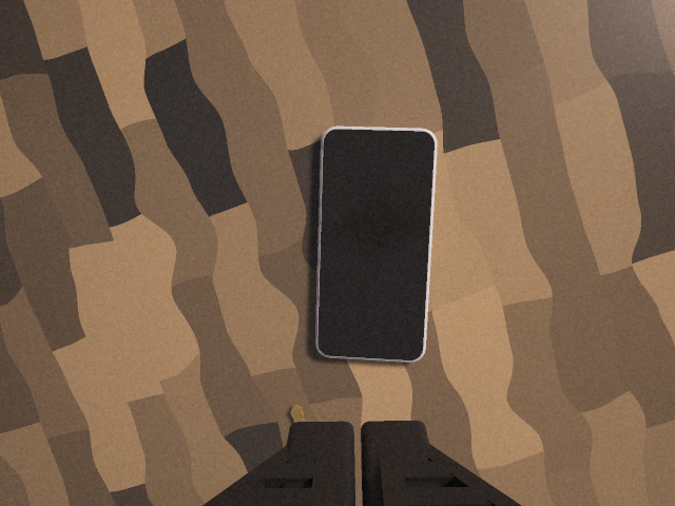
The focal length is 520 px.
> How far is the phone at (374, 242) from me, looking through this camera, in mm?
The depth is 338 mm.
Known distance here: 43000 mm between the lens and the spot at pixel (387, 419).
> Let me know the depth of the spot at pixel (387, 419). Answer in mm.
43000 mm can't be right. It looks like about 362 mm.
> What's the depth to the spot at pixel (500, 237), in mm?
Depth: 340 mm.
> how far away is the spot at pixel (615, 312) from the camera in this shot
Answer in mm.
Approximately 340 mm.
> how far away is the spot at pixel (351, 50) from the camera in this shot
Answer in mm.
That's 331 mm.
